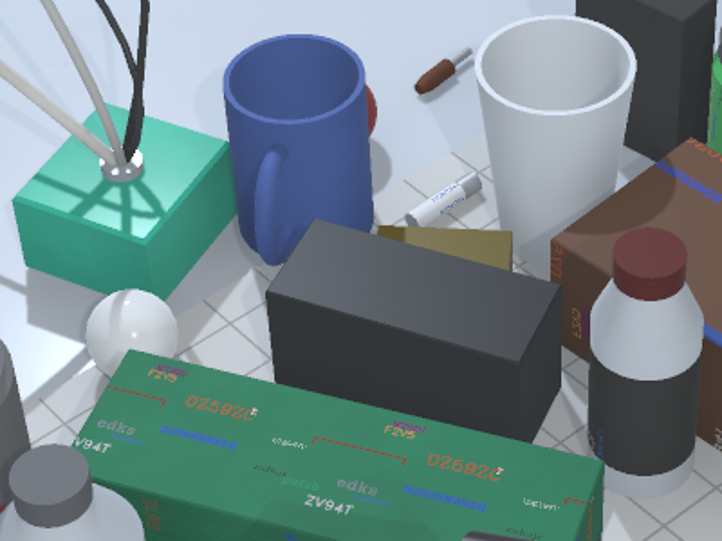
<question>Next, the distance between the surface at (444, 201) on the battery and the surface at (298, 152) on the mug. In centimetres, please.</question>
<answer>9.9 centimeters</answer>
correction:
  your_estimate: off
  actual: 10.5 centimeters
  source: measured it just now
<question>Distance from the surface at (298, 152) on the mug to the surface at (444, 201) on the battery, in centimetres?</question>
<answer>10.5 centimeters</answer>
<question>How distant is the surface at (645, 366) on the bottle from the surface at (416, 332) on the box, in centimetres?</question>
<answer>11 centimeters</answer>
